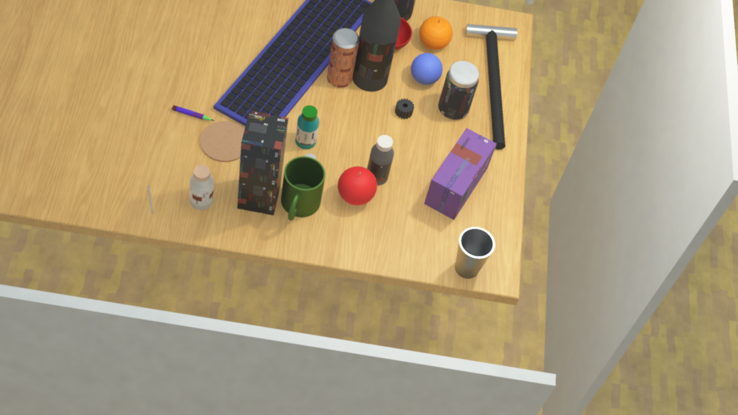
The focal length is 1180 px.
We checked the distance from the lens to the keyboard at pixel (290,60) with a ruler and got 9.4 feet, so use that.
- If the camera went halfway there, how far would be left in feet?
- 4.7 feet
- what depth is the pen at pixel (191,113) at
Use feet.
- 9 feet
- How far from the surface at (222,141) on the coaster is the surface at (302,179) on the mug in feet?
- 0.7 feet
